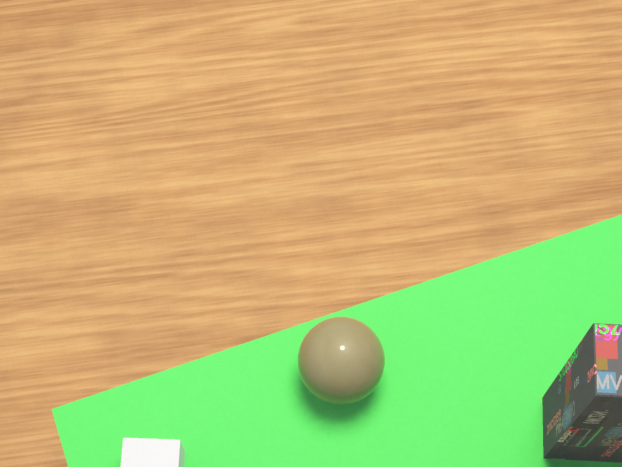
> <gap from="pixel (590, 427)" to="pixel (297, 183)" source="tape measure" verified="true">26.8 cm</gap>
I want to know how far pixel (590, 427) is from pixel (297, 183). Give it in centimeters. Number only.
26.8
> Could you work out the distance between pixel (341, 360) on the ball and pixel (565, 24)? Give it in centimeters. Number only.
31.9
